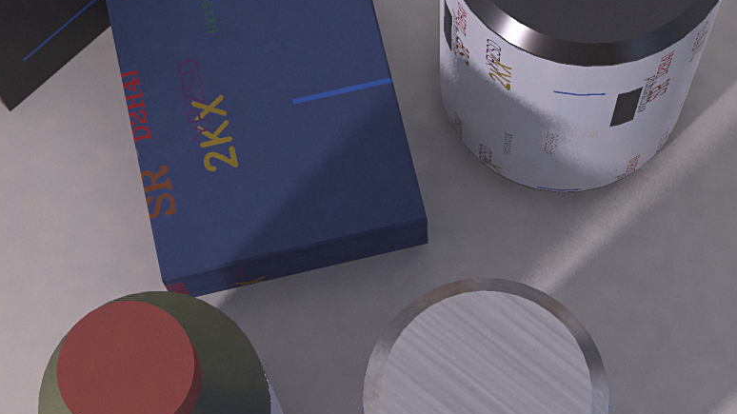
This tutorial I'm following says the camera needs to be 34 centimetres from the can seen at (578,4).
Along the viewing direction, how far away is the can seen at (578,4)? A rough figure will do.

About 43 centimetres.

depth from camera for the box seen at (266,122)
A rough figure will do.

About 52 centimetres.

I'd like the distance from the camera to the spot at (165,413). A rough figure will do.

About 39 centimetres.

